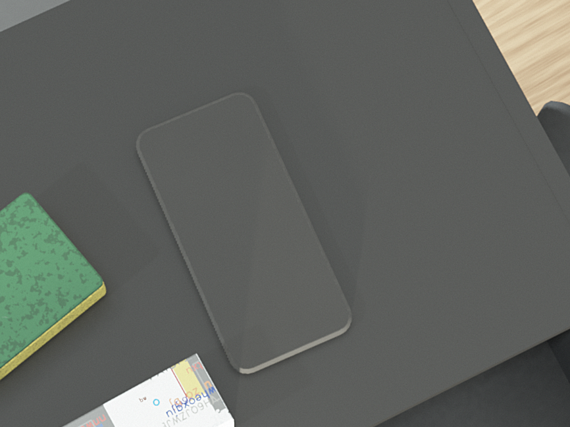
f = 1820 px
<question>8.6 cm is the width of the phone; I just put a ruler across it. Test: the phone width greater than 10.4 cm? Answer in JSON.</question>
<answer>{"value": false}</answer>
